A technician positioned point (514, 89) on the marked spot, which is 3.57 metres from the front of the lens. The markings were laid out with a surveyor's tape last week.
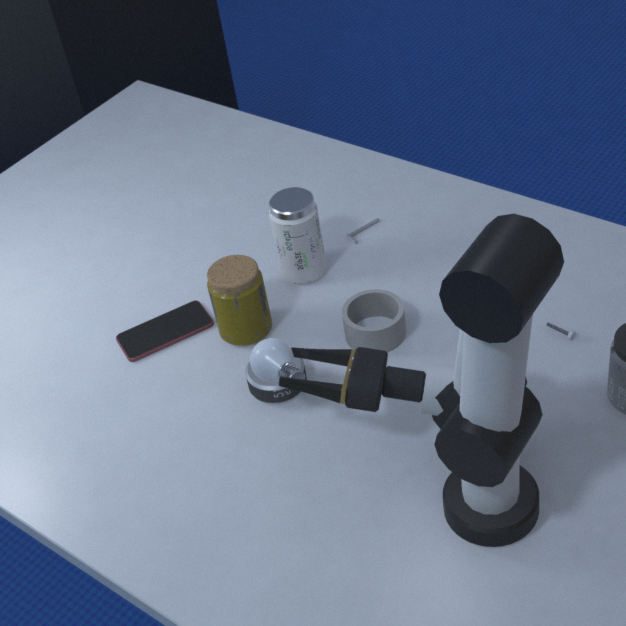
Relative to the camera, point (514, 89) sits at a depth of 3.57 metres.
